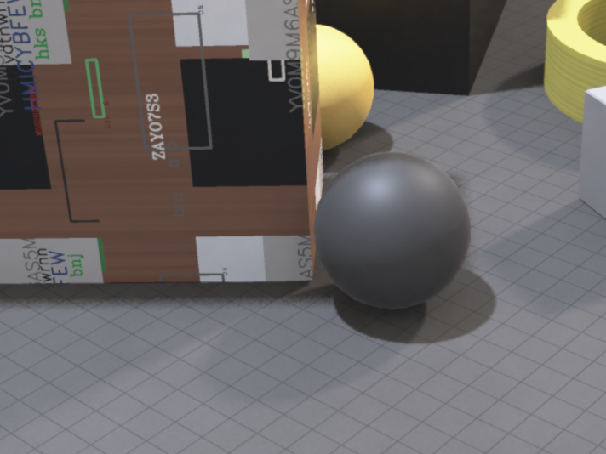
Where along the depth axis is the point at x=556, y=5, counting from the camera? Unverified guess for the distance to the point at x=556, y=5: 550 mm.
Looks like 458 mm.
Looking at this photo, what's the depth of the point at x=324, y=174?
Somewhere near 407 mm.
